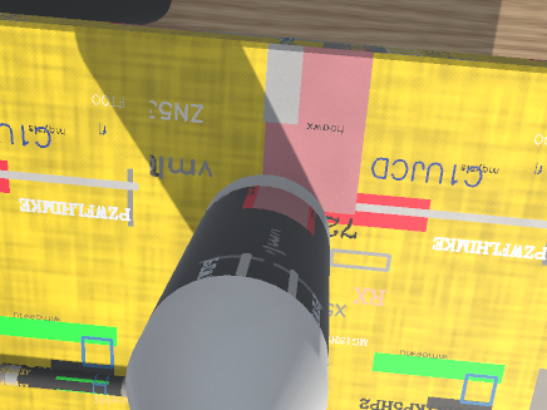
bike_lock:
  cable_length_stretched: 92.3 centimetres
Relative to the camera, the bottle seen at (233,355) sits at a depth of 15.2 centimetres.
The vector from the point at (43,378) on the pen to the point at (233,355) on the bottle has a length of 17.9 centimetres.
